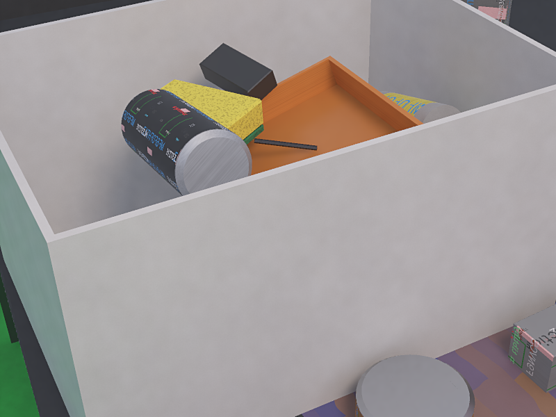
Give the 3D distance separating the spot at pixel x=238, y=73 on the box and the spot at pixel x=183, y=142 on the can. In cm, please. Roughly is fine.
About 21 centimeters.
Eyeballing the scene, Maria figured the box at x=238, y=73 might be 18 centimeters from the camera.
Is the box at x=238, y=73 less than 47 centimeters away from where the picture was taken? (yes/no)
No
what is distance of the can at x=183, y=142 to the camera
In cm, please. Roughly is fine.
Looks like 57 centimeters.
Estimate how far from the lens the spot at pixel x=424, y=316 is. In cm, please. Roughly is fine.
The spot at pixel x=424, y=316 sits about 68 centimeters away.
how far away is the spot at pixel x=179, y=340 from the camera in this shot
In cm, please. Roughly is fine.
Roughly 58 centimeters.
